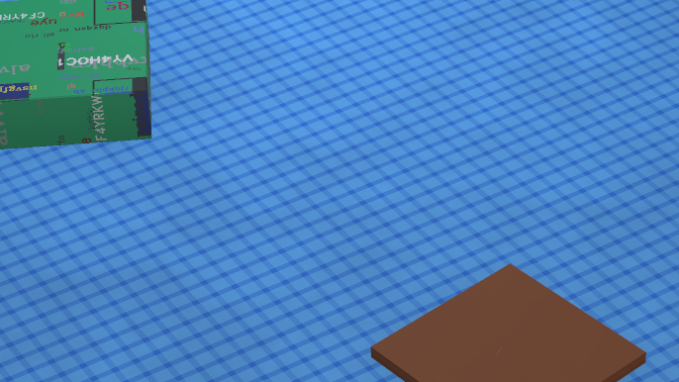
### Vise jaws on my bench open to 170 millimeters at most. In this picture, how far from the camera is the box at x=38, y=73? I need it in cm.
139 centimeters

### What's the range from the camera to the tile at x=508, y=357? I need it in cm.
121 centimeters

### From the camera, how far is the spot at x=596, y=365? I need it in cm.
120 centimeters

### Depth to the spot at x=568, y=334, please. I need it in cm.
122 centimeters

